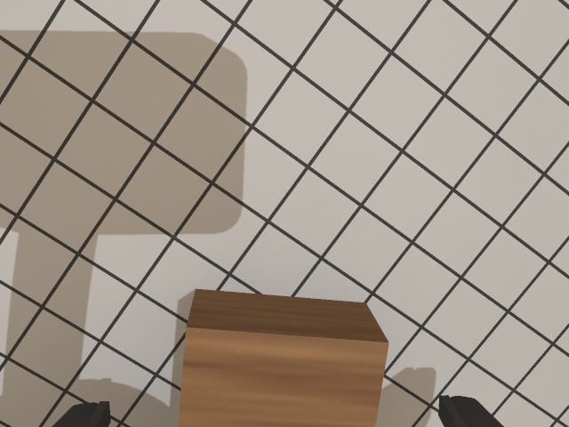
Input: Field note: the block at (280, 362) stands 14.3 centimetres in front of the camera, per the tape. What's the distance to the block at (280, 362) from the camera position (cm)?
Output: 14.3
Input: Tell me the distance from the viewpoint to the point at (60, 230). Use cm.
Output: 15.9
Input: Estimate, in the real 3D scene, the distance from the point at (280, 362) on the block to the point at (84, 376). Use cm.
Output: 6.7
